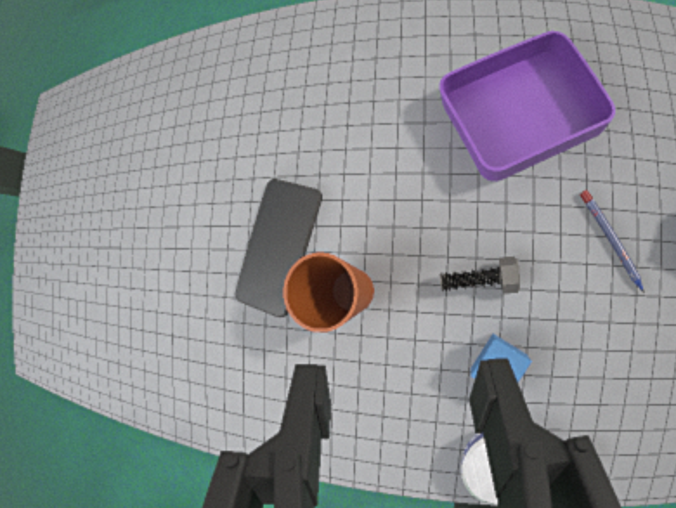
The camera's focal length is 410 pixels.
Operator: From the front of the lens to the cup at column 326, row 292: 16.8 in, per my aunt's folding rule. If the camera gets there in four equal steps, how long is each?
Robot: 4.2 in.
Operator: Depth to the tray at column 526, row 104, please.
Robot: 15.2 in.
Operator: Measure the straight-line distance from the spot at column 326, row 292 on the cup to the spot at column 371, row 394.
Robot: 4.8 in.
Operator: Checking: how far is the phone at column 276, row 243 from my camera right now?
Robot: 18.2 in.
